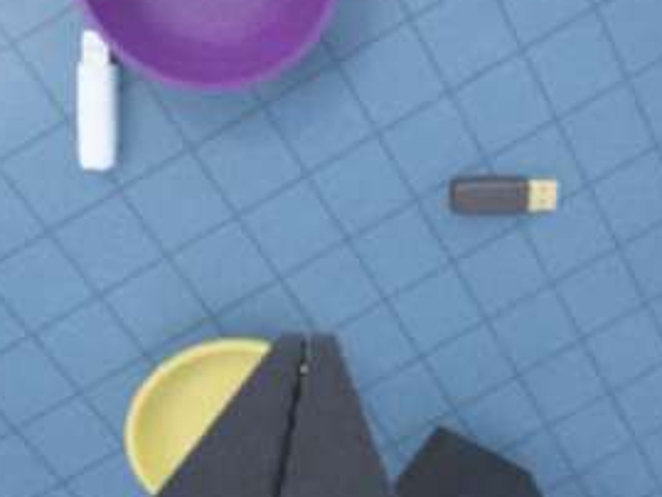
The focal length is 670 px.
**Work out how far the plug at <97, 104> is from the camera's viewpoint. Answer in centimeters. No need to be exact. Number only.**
24

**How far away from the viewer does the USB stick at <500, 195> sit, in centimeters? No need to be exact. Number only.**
27

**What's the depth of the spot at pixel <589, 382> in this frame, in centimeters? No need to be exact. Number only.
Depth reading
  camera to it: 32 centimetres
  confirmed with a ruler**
32

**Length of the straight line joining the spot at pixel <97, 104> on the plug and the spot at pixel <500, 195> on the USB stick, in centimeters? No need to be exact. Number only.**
16

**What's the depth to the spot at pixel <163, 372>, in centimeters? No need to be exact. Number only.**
28

